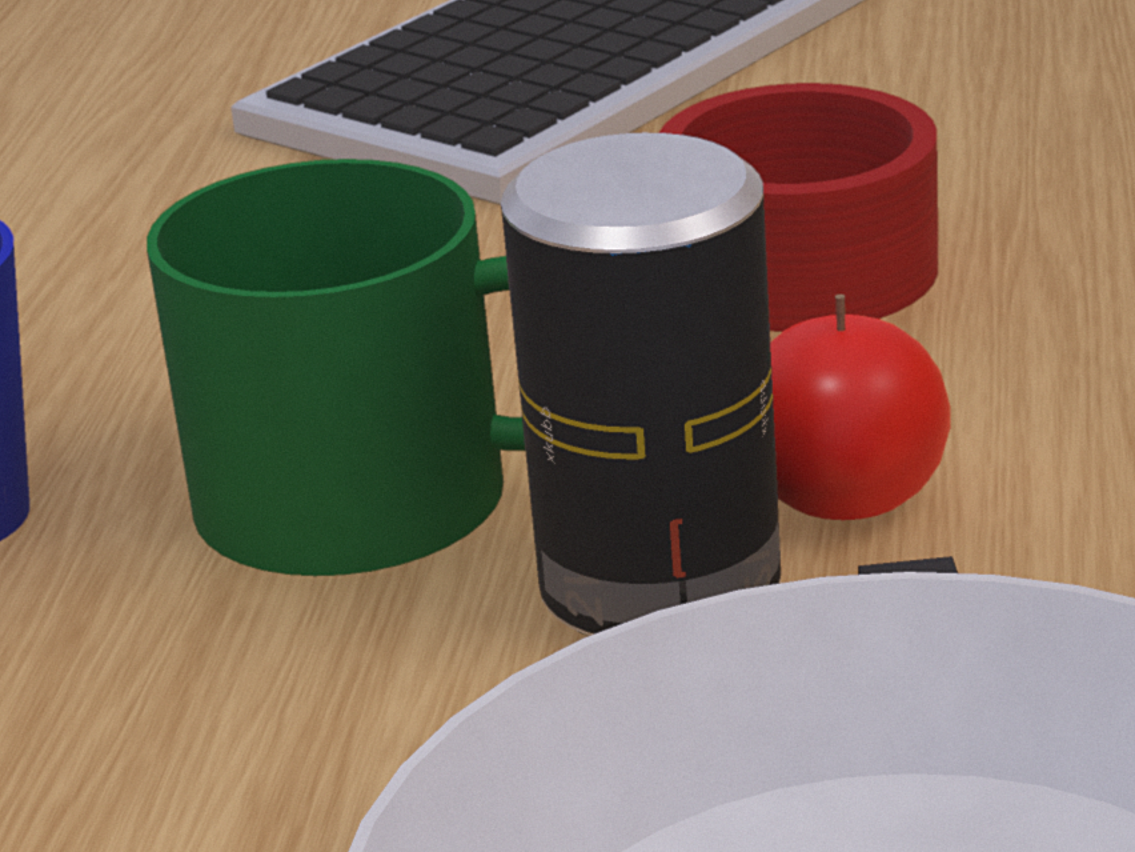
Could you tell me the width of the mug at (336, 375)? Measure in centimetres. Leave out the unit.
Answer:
8.7
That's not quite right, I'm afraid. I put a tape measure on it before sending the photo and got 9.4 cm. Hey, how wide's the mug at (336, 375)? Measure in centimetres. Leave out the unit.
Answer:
9.4
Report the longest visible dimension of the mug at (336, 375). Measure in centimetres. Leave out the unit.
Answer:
13.3
